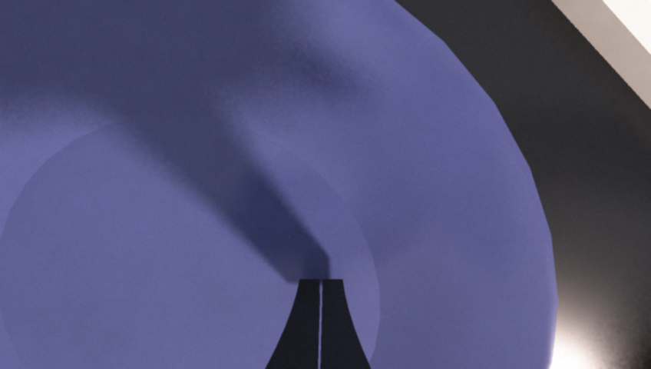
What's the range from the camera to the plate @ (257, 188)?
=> 13.5cm.
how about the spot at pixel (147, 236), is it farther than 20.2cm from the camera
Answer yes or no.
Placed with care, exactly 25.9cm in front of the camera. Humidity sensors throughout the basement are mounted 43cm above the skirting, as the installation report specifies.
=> Yes
